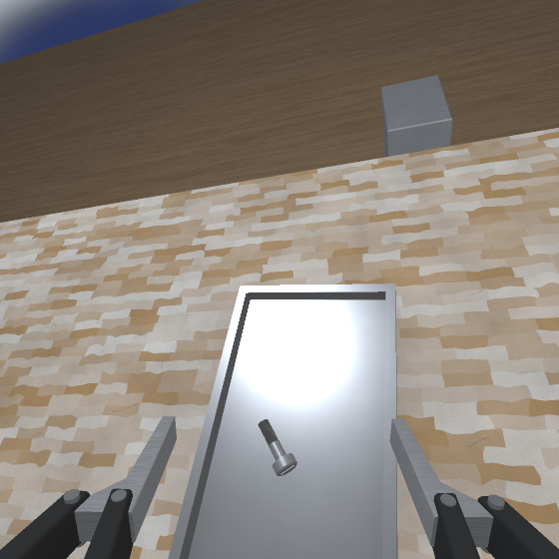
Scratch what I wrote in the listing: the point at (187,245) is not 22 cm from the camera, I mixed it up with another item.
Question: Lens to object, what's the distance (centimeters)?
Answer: ~40.7 cm

